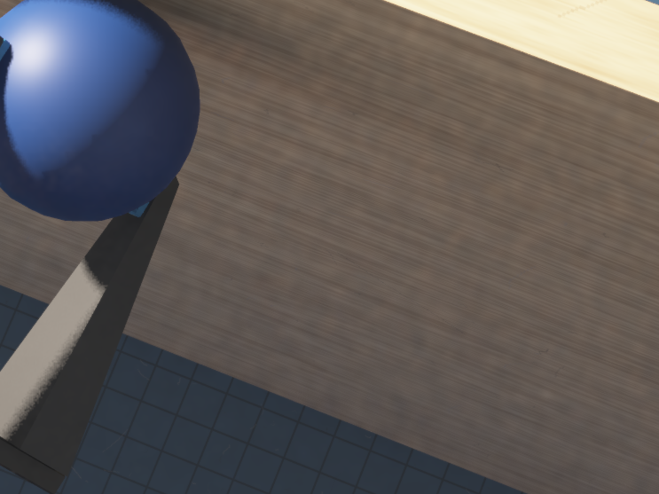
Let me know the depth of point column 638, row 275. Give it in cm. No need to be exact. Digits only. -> 54
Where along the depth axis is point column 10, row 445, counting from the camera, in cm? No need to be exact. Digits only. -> 45
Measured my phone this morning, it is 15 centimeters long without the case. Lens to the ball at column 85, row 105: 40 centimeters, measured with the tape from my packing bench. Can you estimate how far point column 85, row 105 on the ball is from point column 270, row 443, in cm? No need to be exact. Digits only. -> 77
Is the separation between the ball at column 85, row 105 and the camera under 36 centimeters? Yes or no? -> No
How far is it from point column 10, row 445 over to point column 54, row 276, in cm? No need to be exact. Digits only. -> 60
